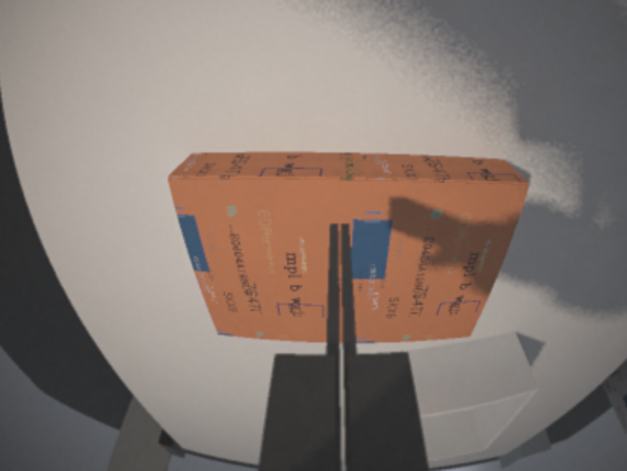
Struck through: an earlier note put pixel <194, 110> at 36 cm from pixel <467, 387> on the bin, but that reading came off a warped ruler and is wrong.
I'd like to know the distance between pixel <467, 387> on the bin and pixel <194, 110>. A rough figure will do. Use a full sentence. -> The direct distance between pixel <467, 387> on the bin and pixel <194, 110> works out to 30 cm.
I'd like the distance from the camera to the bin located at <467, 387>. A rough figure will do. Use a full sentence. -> The distance from the camera to the bin located at <467, 387> is 24 cm.
